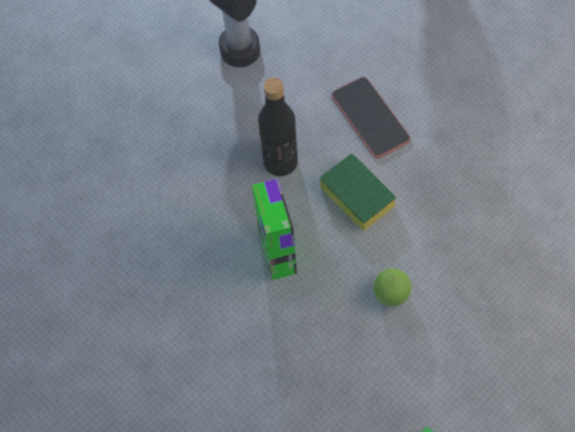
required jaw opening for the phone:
0.07 meters
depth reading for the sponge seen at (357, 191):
1.59 meters
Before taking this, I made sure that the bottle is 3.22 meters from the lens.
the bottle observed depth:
3.22 meters
